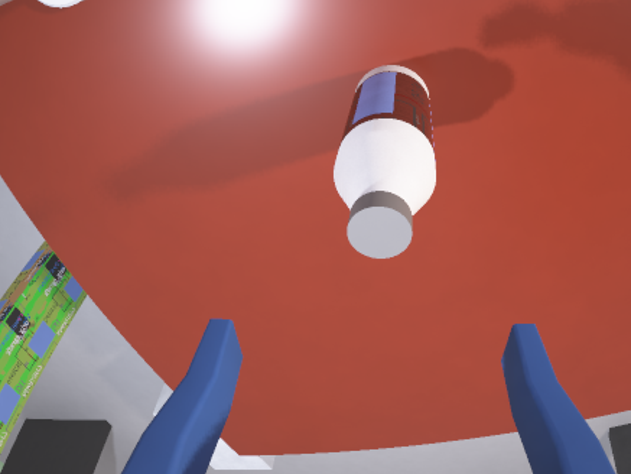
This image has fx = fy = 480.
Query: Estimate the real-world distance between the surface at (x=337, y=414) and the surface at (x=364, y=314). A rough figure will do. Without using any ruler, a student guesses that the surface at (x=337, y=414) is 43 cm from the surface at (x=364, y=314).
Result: 21 cm
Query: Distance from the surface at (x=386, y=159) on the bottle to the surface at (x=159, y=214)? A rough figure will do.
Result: 29 cm
